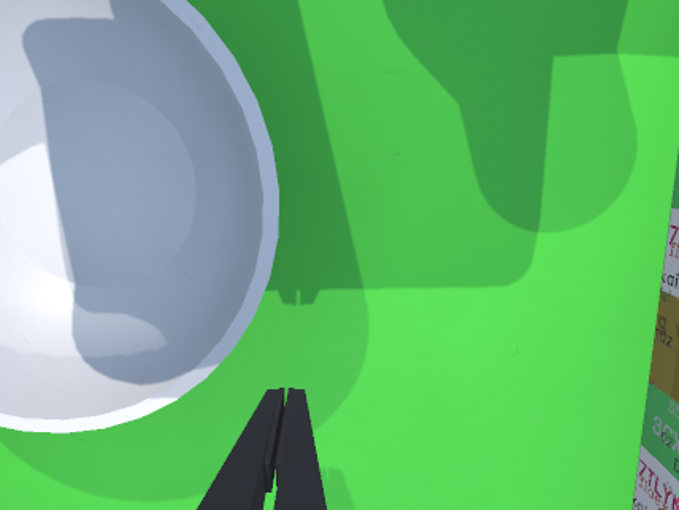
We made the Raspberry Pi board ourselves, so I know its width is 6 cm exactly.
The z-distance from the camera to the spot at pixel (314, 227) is 13 cm.
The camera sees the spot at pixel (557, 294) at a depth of 14 cm.
